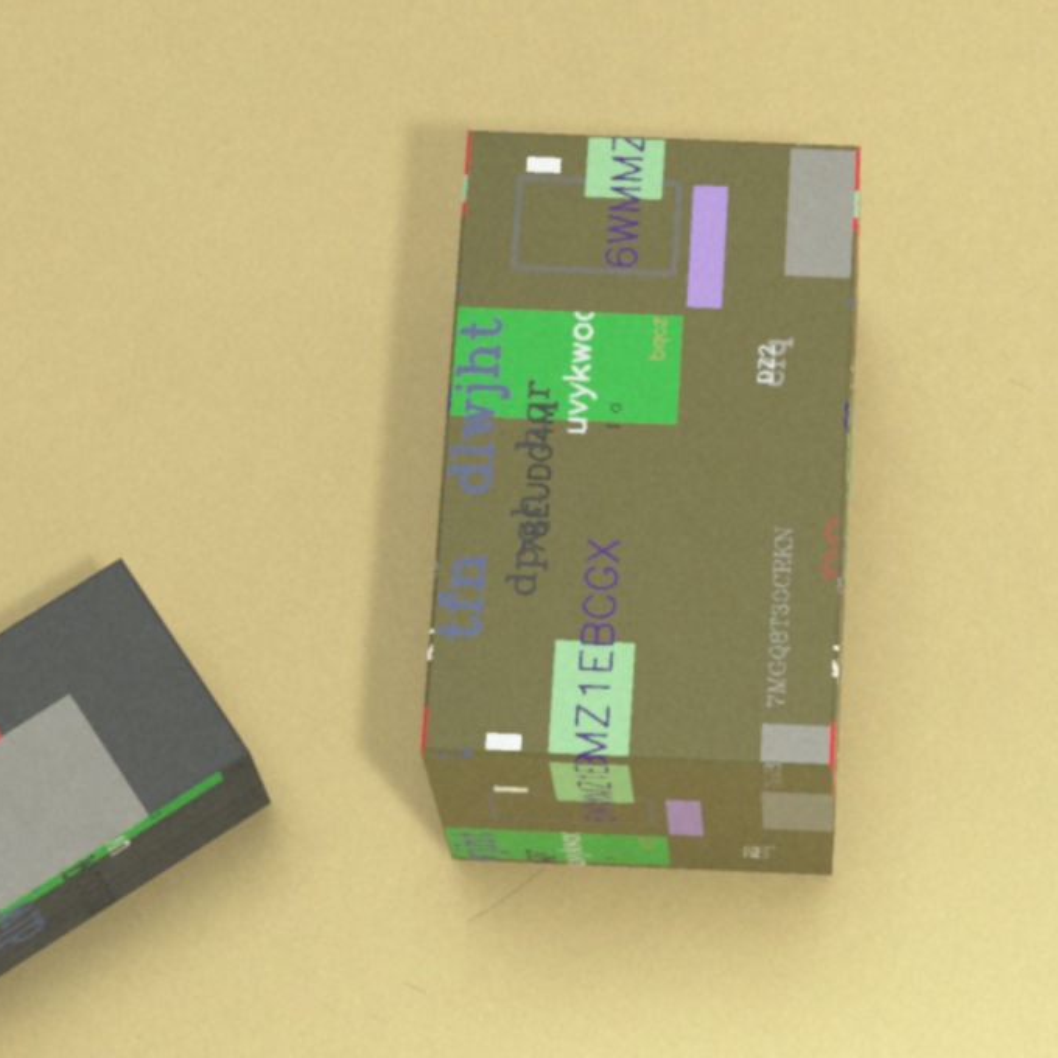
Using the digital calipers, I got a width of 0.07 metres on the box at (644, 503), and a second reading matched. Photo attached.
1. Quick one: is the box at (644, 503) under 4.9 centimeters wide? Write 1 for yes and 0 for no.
0
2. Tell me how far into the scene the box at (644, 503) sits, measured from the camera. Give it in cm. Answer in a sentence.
The camera is 80 centimeters from the box at (644, 503).
